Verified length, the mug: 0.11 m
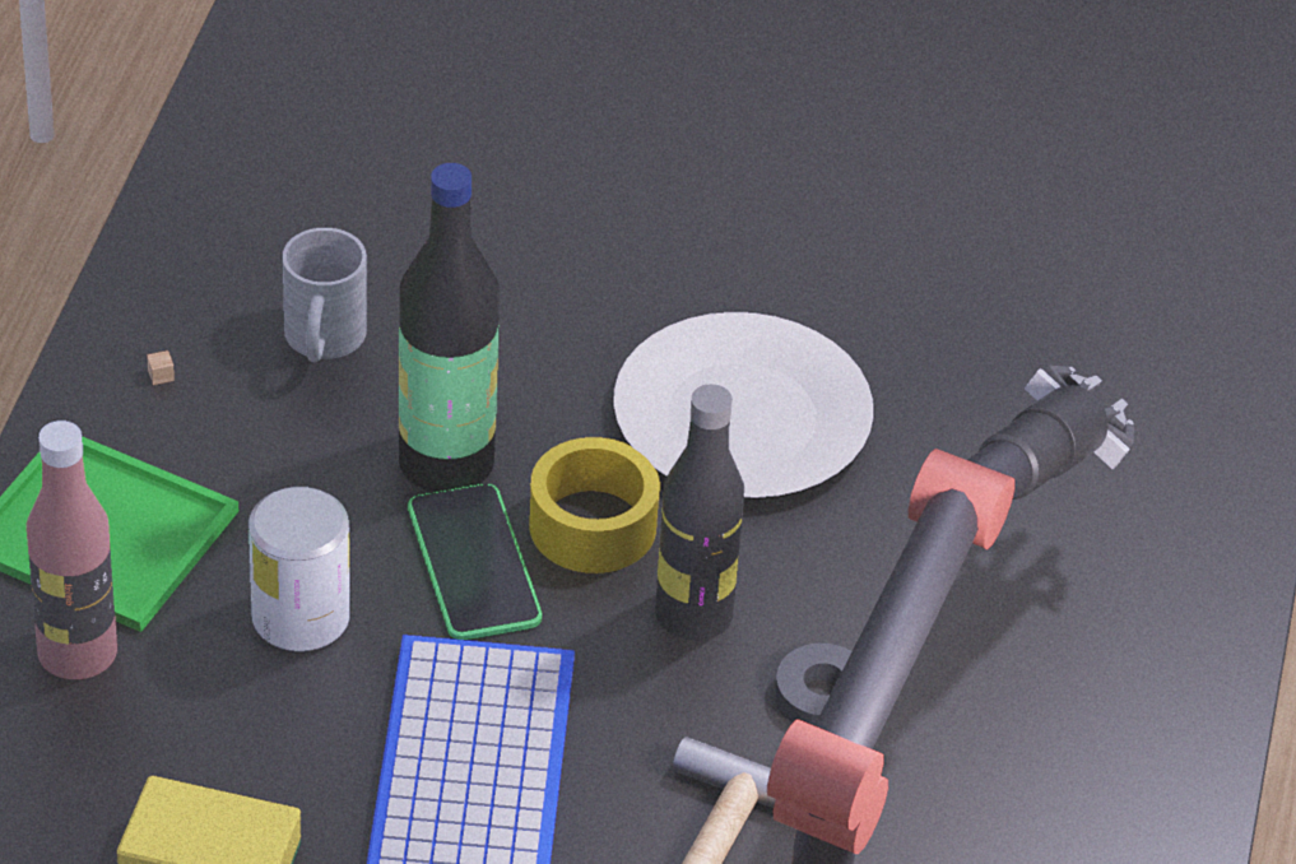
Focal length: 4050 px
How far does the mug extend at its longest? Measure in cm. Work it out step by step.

True span = 11.0 cm (as stated)
So the length is 11.0 cm.
